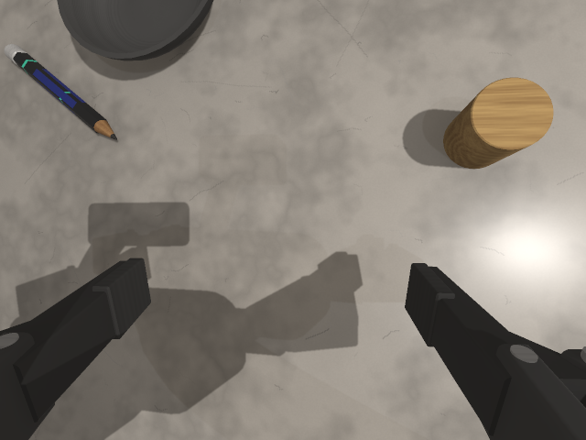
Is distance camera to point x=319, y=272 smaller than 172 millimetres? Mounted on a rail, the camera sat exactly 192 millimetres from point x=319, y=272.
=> No.
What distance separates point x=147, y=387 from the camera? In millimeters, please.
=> 209 millimetres.
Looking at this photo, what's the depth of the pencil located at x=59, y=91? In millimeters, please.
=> 224 millimetres.
